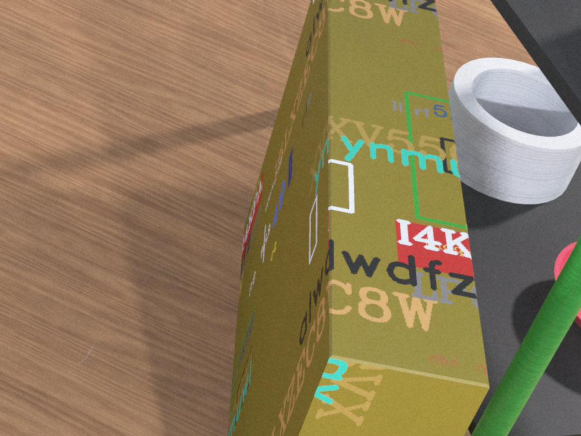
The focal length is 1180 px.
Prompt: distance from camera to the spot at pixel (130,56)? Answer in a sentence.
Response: The spot at pixel (130,56) has a depth from the camera of 83 centimeters.

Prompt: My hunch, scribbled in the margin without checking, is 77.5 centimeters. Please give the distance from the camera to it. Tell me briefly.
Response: The spot at pixel (130,56) sits 83 centimeters from the camera.

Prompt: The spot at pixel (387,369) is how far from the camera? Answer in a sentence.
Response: The camera sees the spot at pixel (387,369) at a depth of 38.5 centimeters.

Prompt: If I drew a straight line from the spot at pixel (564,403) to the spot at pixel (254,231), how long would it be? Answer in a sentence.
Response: The straight-line distance between the spot at pixel (564,403) and the spot at pixel (254,231) is 19.9 centimeters.

